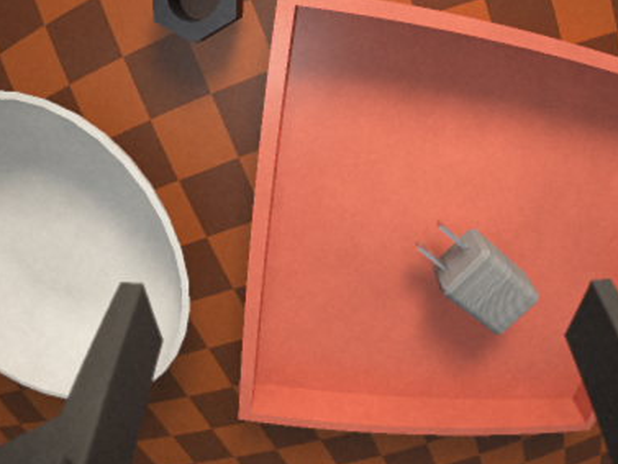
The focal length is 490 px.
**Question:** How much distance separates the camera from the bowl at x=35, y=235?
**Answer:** It's roughly 22cm from the lens.

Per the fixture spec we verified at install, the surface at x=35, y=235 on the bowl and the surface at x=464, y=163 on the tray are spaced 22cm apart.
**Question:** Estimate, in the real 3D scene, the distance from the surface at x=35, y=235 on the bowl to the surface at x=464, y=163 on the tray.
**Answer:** The answer is 22cm.

